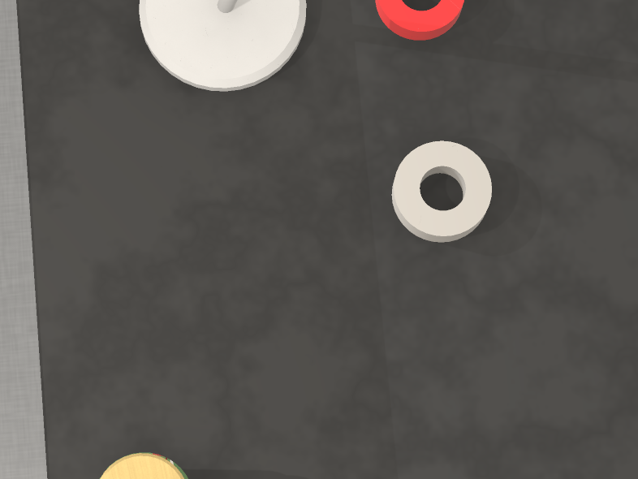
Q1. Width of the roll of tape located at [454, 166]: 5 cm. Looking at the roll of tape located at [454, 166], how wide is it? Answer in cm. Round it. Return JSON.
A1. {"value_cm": 5}

